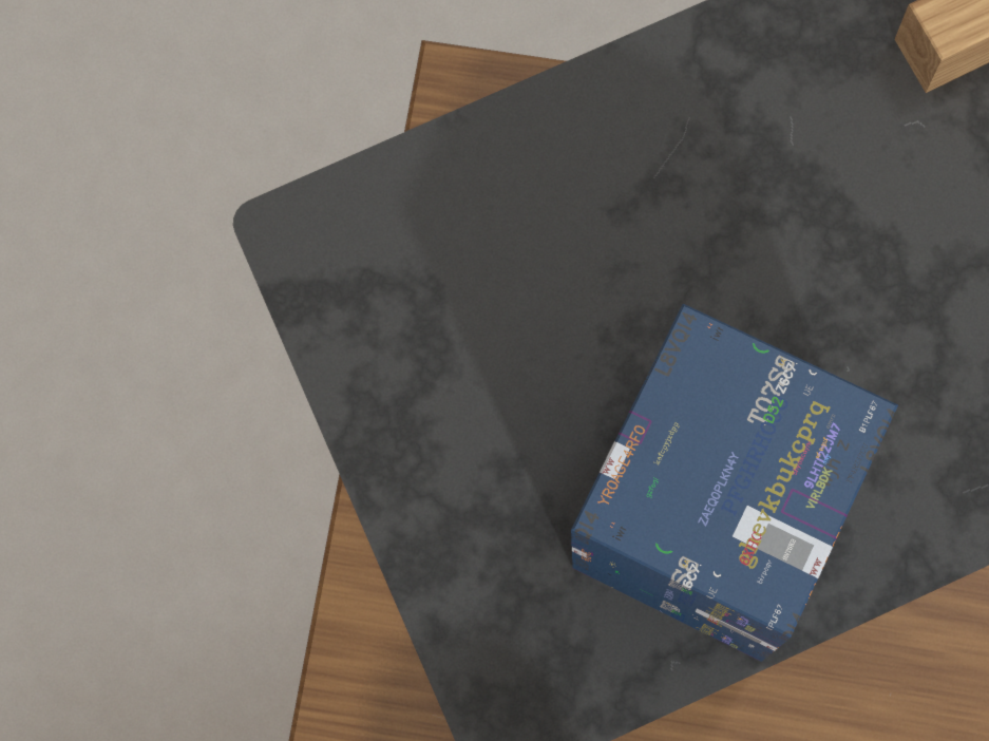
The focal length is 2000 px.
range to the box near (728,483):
23.4 in
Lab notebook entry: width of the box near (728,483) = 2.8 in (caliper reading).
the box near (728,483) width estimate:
2.8 in
